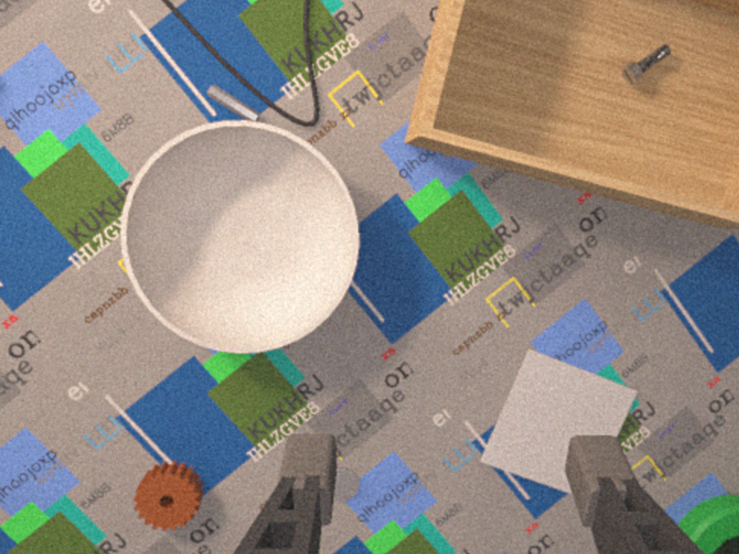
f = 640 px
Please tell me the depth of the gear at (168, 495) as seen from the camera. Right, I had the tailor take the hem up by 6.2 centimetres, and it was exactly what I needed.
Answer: 44.2 centimetres.
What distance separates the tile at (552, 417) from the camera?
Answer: 45.7 centimetres.
